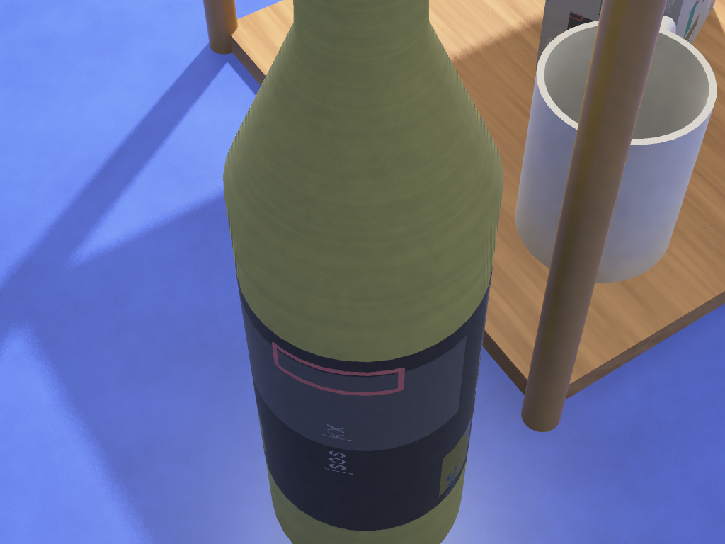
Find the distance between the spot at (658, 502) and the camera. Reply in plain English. The spot at (658, 502) sits about 18.1 in away.
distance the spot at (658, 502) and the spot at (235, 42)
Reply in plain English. Somewhere around 12.4 in.
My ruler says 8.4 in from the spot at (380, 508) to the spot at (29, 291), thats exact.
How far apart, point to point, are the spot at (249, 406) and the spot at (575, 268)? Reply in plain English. It comes to 6.4 in.
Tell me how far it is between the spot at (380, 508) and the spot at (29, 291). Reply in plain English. Based on your figure, 8.4 in.
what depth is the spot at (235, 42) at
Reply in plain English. 23.8 in.
